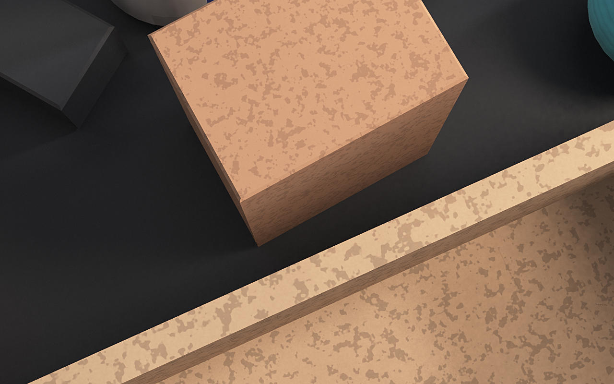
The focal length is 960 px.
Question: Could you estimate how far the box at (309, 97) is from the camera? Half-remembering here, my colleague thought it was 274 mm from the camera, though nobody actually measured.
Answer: 249 mm.

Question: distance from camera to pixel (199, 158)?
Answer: 340 mm.

